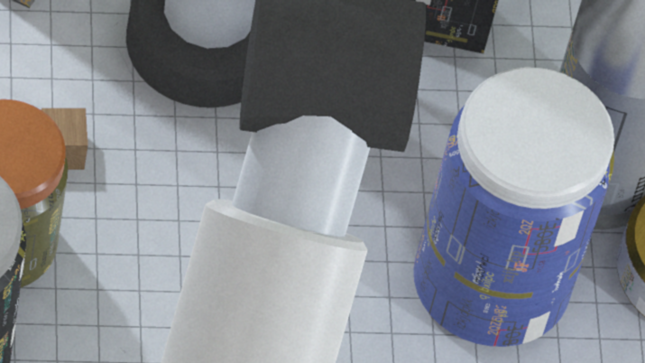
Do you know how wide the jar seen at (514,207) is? ~0.08 m
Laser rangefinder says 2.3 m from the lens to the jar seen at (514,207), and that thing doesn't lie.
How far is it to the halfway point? 1.15 m
